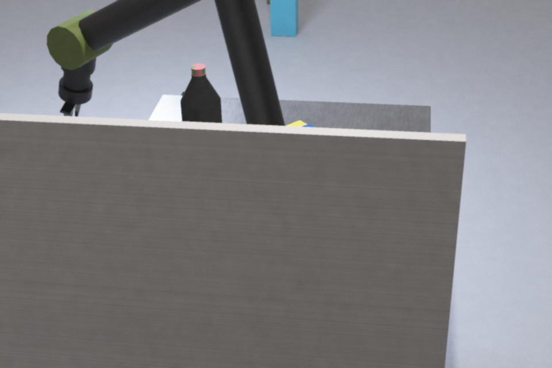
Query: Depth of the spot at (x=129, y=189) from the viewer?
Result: About 130 centimetres.
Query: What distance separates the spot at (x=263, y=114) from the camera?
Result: About 175 centimetres.
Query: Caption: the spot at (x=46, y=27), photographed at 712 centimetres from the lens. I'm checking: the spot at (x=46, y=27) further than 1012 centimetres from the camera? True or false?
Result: False.
